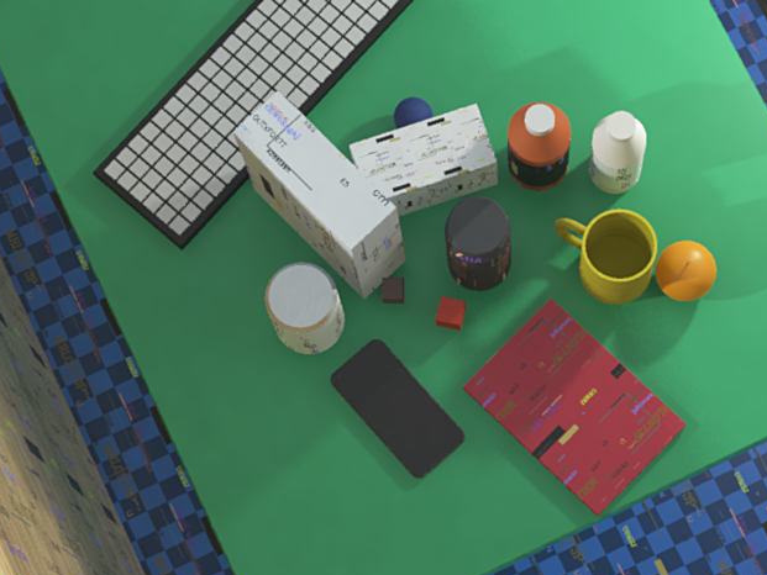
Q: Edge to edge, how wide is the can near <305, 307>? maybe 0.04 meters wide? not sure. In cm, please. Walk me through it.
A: Depth ≈ 227.6 cm
Endpoints: (273, 321), (338, 294)
Apparent span = √((338 − 273)² + (321 − 294)²) = 70 px
Focal length ≈ 2230 px
Actual span = depth × apparent span ÷ focal length = 227.6 × 70 ÷ 2230 = 7.1 cm
